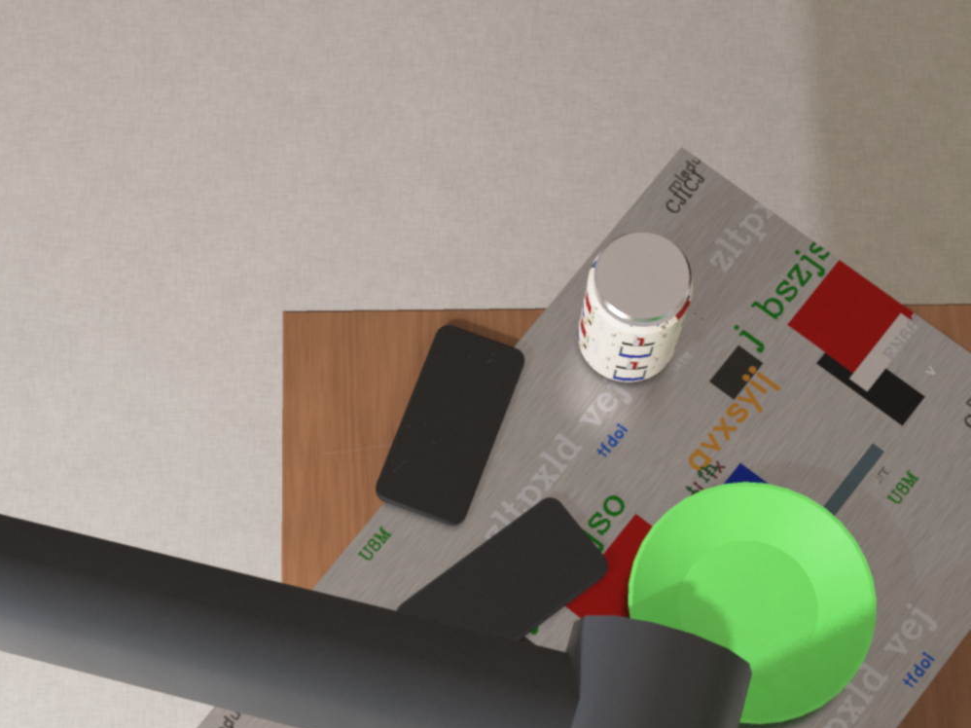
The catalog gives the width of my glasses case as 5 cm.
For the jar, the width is 8 cm.
